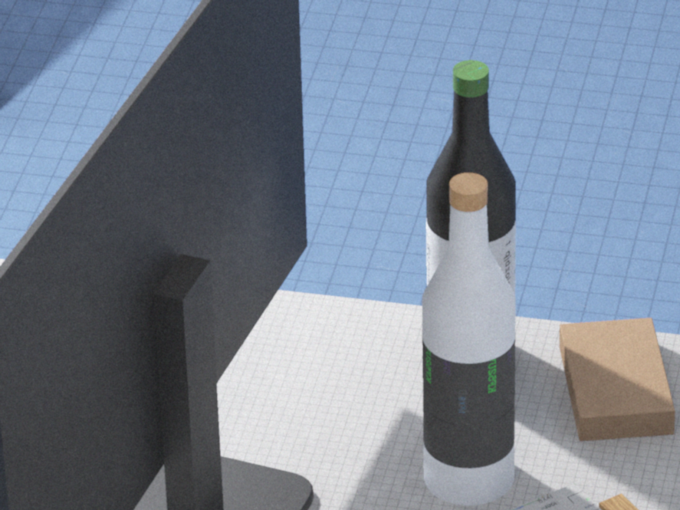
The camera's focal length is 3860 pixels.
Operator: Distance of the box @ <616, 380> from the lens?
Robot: 3.3 m
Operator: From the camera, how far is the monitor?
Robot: 3.01 m
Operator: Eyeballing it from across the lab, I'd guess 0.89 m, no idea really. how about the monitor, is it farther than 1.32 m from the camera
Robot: yes
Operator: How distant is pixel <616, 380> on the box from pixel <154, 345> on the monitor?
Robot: 0.47 m
